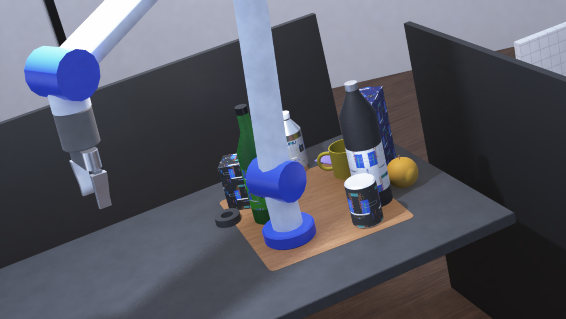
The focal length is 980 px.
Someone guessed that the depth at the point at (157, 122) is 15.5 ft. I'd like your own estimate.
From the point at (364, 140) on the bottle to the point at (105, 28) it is 2.4 ft.
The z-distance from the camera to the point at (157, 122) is 9.2 ft.
